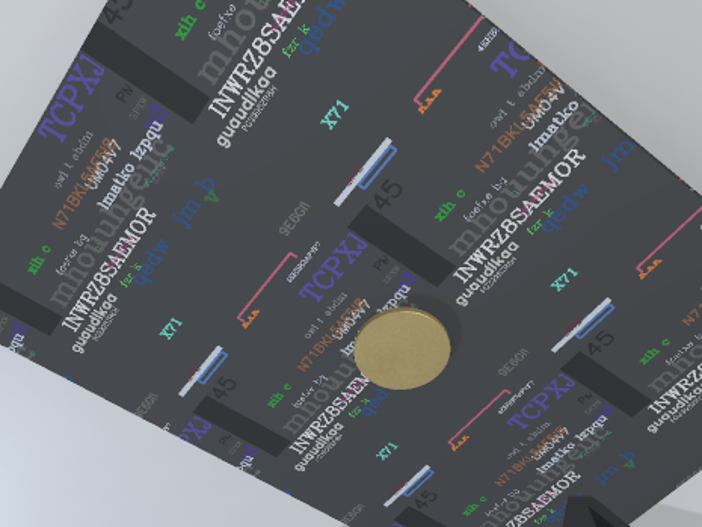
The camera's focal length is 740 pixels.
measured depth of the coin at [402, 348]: 172 mm
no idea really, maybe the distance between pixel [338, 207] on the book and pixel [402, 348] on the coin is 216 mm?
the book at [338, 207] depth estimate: 157 mm
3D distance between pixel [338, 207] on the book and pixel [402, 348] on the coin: 38 mm
